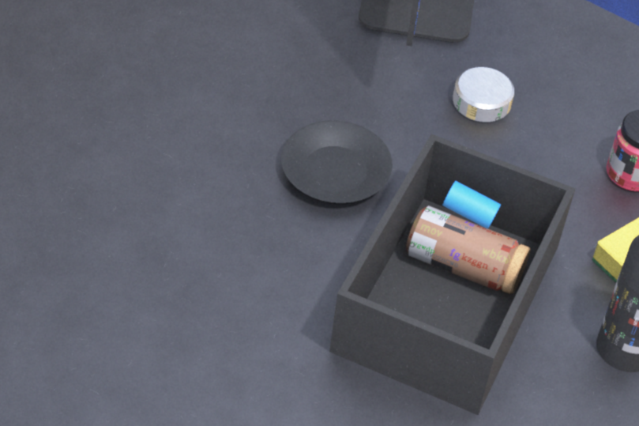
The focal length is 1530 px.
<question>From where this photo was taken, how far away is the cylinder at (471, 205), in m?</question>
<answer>1.97 metres or so.</answer>
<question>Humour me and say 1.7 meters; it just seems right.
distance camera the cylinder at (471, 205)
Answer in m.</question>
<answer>Its depth is about 1.97 metres.</answer>
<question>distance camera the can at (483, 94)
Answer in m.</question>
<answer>It's roughly 2.19 metres from the lens.</answer>
